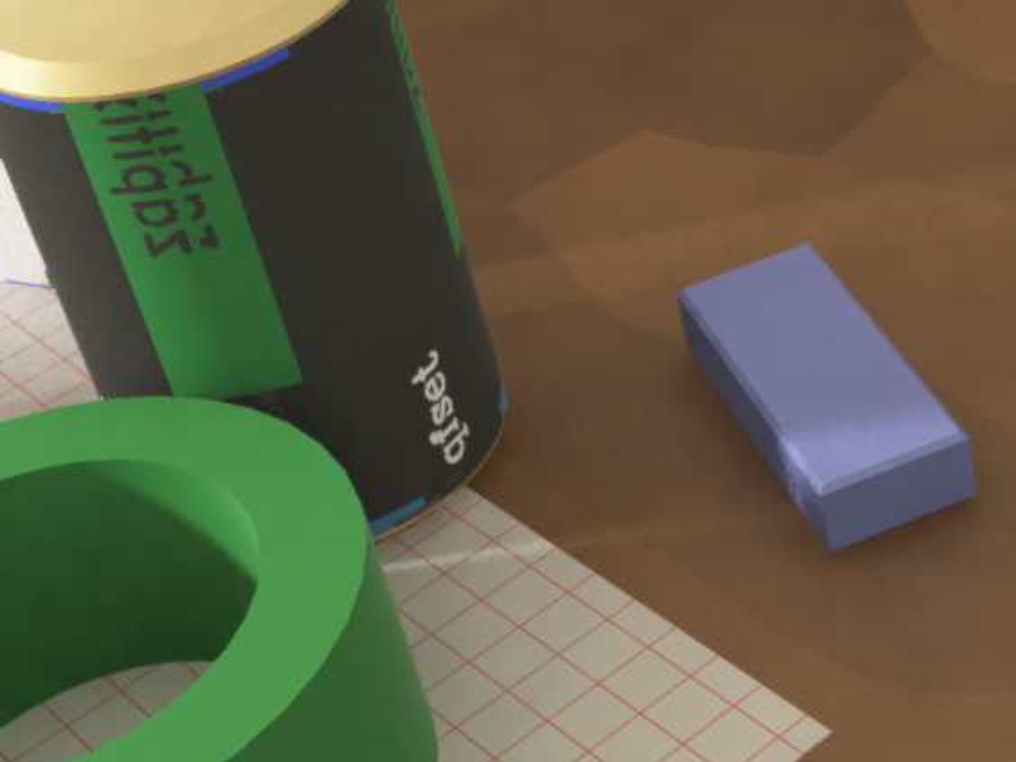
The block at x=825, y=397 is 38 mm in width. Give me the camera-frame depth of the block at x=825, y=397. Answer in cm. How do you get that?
Actual size ≈ 3.8 cm (your figure)
Opposite edges: (754, 443), (892, 347)
Apparent size = √((892 − 754)² + (443 − 347)²) = 168 px
Focal length ≈ 2480 px
Distance = focal length × actual size ÷ apparent size = 2480 × 3.8 ÷ 168 = 56.1 cm
